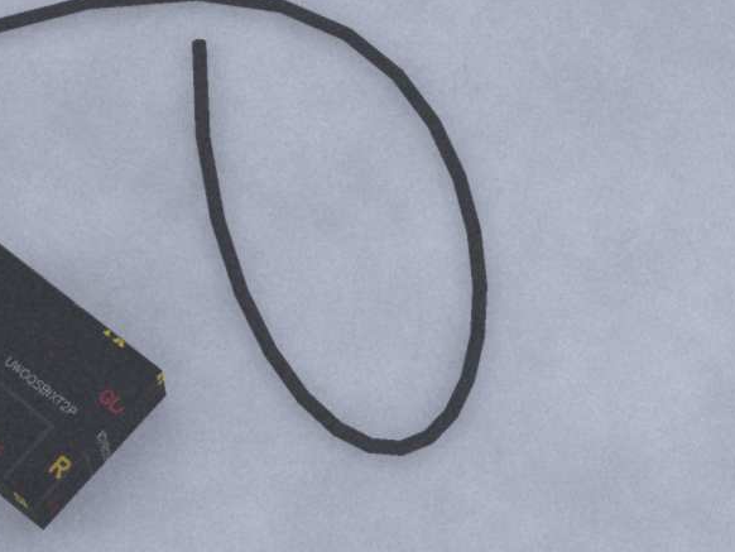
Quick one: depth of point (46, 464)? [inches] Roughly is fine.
36 inches.
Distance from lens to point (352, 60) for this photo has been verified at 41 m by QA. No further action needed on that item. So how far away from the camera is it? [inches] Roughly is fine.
41 m can't be right. It looks like about 41 inches.
